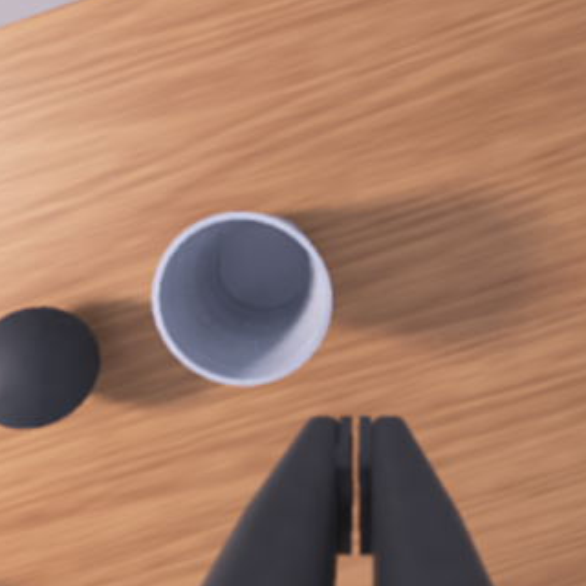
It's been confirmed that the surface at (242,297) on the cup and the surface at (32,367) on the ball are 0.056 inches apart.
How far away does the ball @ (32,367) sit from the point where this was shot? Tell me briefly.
The ball @ (32,367) sits about 12.6 inches away.
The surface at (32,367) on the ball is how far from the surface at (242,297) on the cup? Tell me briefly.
0.056 inches can't be right. It looks like about 4.5 inches.
